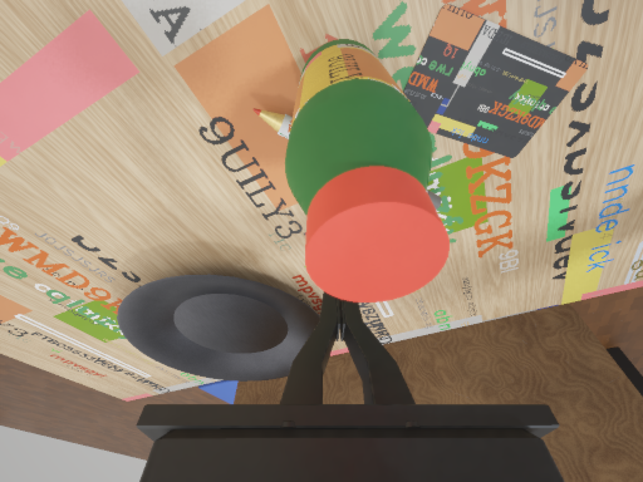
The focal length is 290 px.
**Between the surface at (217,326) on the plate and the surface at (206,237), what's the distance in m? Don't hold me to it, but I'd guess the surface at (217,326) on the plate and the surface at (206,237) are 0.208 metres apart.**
0.127 metres

